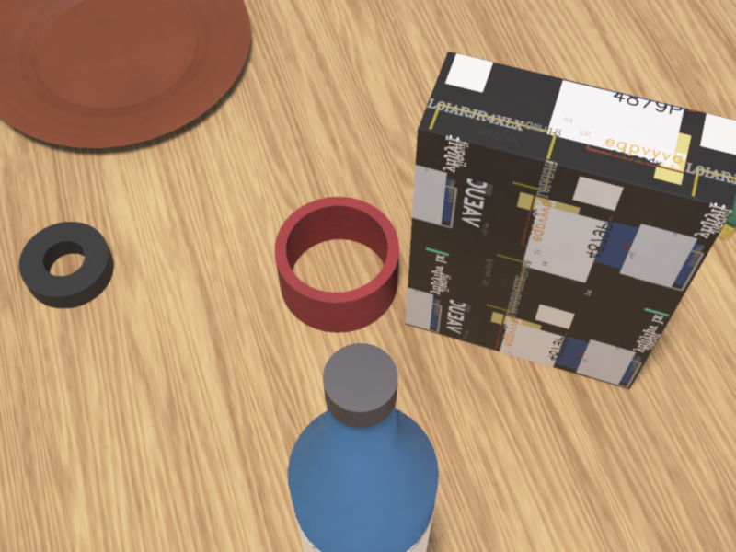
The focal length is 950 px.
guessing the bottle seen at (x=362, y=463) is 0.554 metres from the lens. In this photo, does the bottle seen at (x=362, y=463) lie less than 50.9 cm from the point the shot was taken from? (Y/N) Y
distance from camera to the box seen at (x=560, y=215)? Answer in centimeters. 55.2 cm
